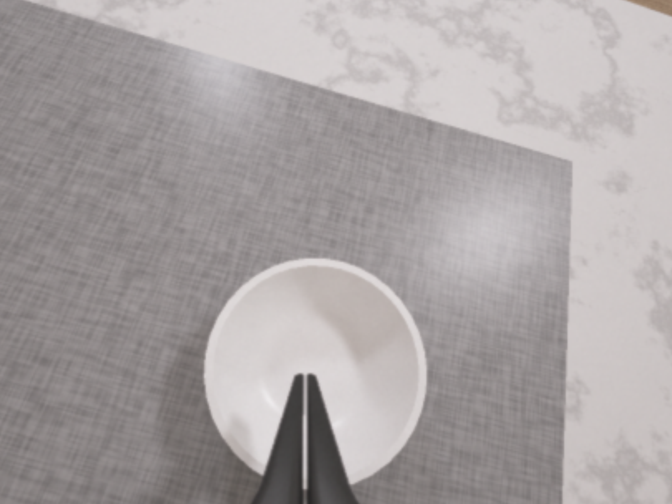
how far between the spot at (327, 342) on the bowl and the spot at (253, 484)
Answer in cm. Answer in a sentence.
It's about 6.5 cm.
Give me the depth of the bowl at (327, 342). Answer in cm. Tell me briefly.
Depth: 15.5 cm.
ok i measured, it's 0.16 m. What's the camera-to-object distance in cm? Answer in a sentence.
That's 16 cm.
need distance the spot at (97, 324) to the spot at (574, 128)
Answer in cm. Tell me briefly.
29.4 cm
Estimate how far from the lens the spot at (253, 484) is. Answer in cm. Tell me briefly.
13.8 cm from the camera.
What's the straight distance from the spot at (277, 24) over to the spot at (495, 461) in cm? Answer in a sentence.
It comes to 27.1 cm.
